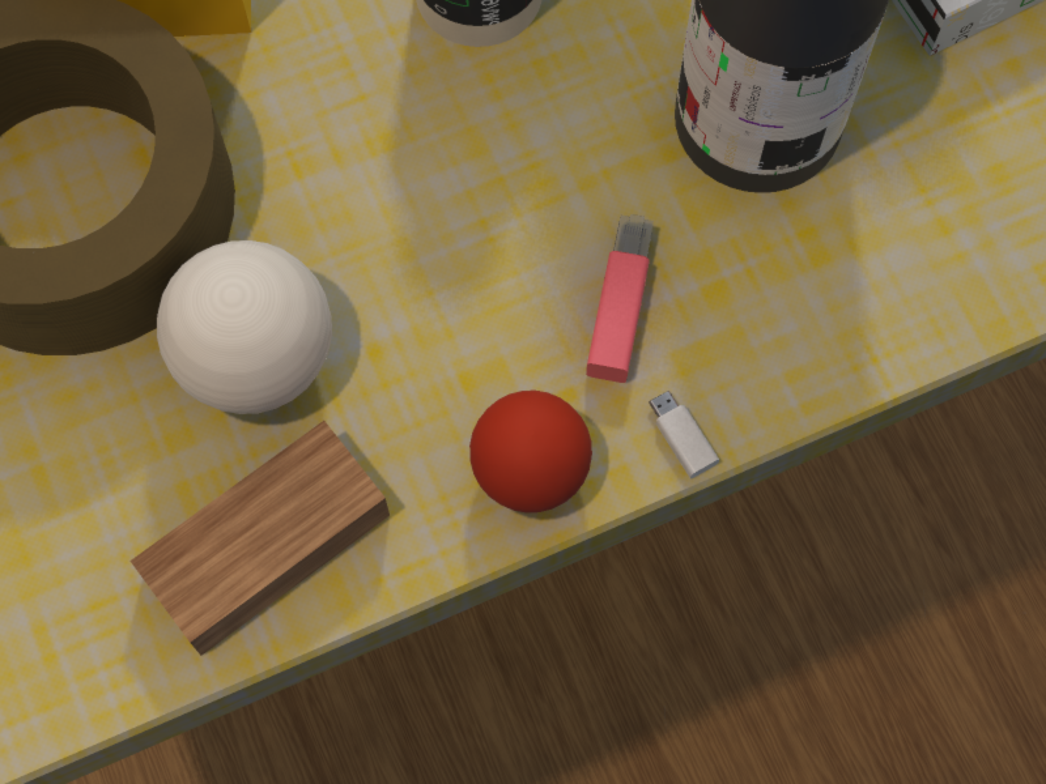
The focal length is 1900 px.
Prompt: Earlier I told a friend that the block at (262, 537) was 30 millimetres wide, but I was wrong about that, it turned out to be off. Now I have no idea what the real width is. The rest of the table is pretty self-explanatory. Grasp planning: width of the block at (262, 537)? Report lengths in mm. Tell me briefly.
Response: Approximately 38 millimetres.

